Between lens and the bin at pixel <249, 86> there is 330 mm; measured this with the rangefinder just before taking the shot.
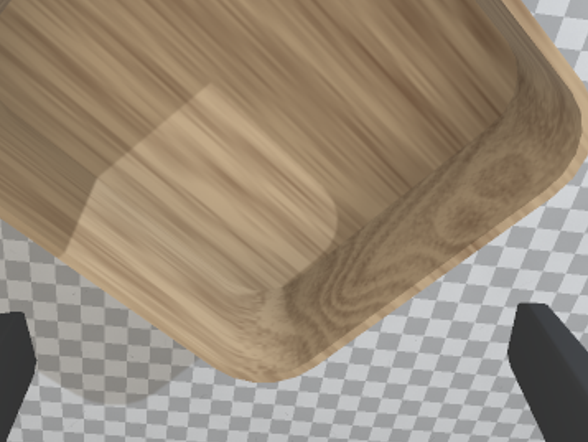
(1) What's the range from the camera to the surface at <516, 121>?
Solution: Depth: 332 mm.
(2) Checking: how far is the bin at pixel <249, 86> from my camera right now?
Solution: That's given as 330 mm.
